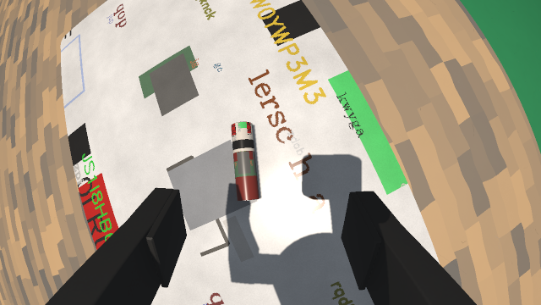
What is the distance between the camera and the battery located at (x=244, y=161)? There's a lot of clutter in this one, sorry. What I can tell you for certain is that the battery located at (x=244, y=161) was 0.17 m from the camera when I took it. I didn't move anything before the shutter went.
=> 0.17 m
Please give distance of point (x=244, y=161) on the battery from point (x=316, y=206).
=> Around 0.06 m
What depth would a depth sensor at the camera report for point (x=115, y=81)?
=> Around 0.21 m
